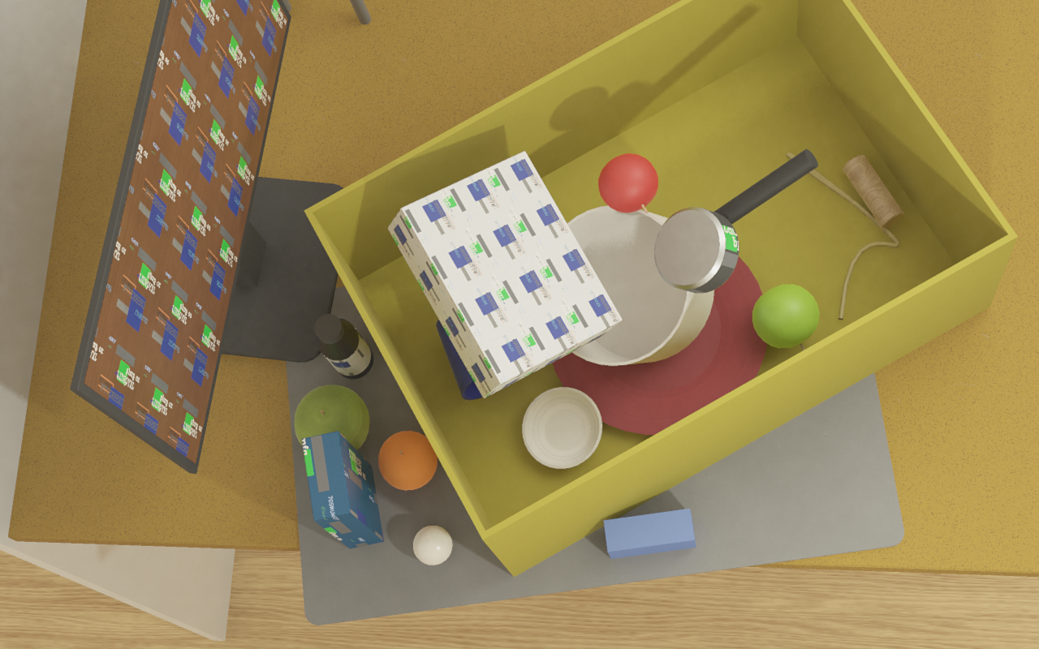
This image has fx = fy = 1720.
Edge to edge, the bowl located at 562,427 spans 0.09 m.
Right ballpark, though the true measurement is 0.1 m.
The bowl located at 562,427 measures 0.1 m across.
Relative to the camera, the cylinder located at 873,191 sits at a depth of 2.17 m.
